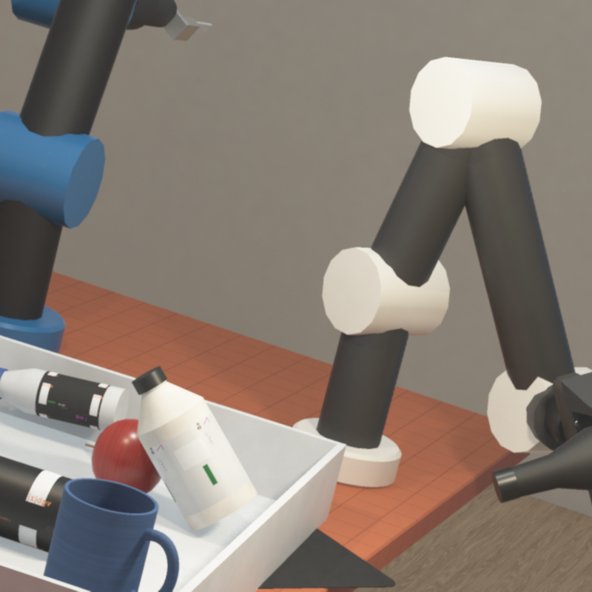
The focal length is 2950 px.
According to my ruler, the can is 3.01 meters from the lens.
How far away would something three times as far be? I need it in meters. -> 9.03
